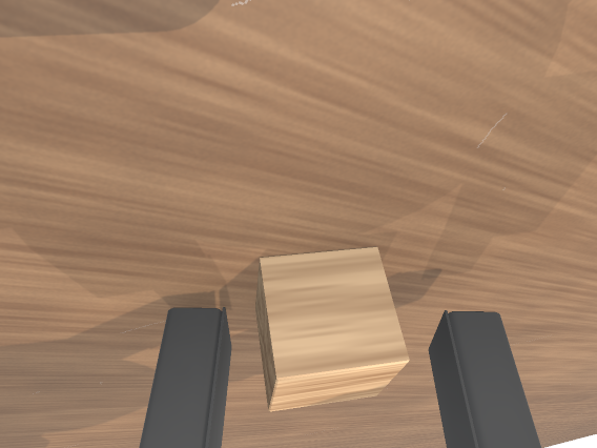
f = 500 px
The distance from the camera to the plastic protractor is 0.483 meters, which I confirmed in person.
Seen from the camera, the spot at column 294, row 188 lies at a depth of 0.092 meters.
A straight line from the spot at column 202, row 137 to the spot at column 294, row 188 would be 0.022 meters long.
